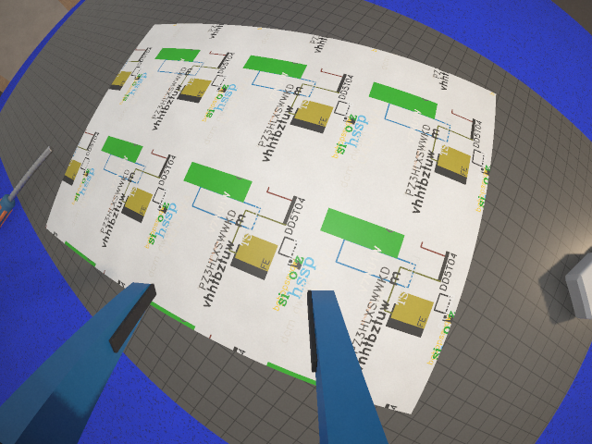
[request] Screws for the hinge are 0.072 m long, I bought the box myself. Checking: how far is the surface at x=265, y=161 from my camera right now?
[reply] 0.161 m
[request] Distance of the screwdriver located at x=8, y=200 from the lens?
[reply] 0.18 m
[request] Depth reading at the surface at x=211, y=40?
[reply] 0.188 m
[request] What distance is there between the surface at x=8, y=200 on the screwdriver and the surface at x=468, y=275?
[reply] 0.381 m
